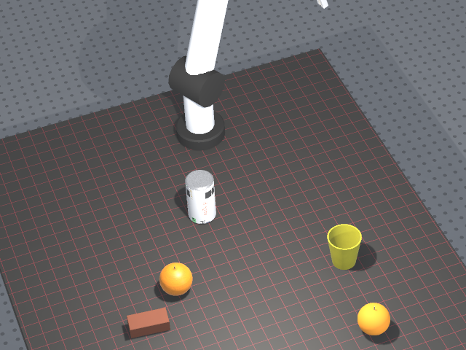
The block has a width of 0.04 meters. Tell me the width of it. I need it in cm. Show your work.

Real size ~ 4.0 cm, as given
There's nothing to calculate: the width is 4.0 cm.
